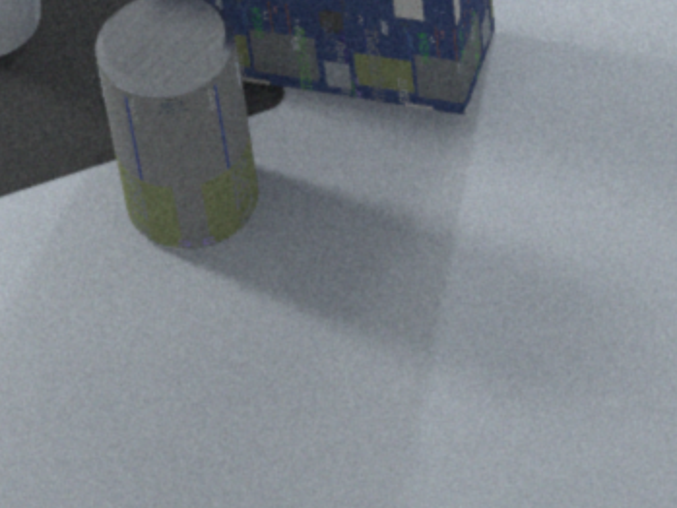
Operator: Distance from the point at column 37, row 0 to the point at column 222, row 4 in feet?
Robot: 0.4 ft
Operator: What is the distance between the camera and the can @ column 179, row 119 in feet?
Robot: 6.3 ft
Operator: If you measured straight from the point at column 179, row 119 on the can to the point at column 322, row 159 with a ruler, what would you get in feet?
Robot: 0.4 ft
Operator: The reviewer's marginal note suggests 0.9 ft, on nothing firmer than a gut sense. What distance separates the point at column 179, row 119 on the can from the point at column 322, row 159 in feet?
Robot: 0.4 ft
